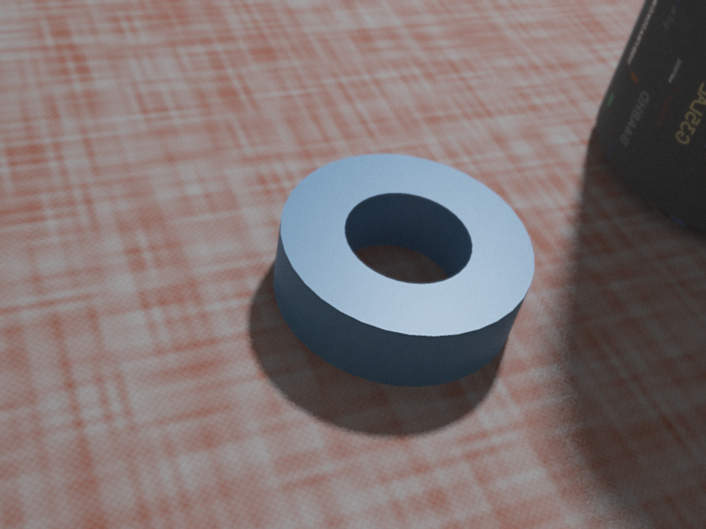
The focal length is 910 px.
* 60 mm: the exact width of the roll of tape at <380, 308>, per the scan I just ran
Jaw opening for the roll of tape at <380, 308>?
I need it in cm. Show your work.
True span = 6.0 cm (from the question)
So the width is 6.0 cm.
